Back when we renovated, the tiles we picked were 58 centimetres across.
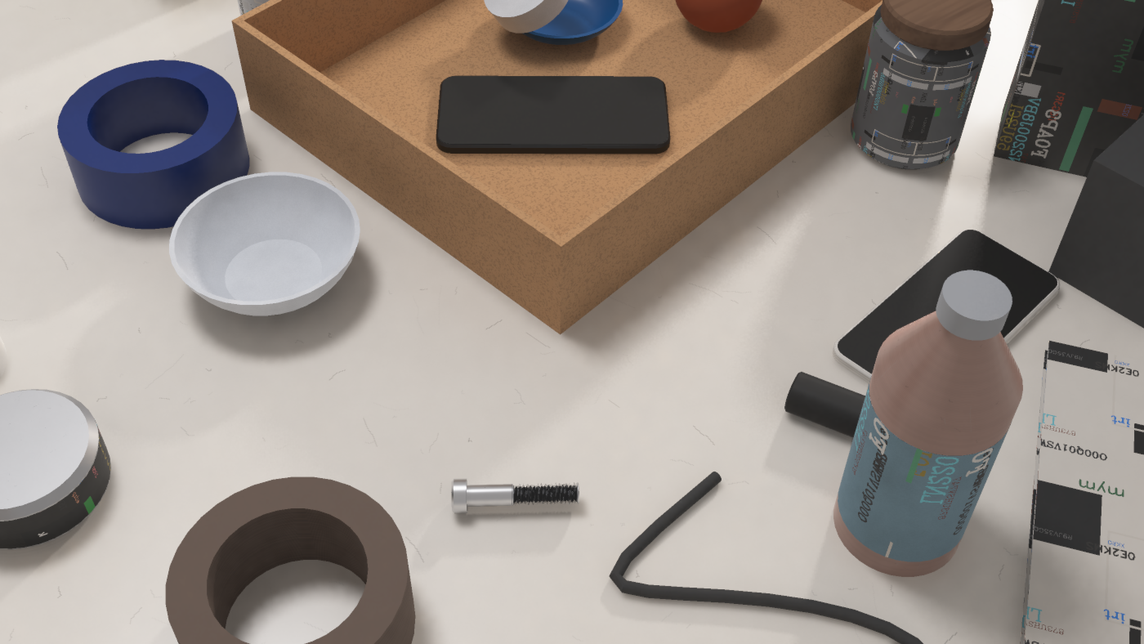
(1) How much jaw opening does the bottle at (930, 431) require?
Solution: 6.5 centimetres
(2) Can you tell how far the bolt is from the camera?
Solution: 71 centimetres
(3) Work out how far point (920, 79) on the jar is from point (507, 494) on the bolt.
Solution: 37.6 centimetres
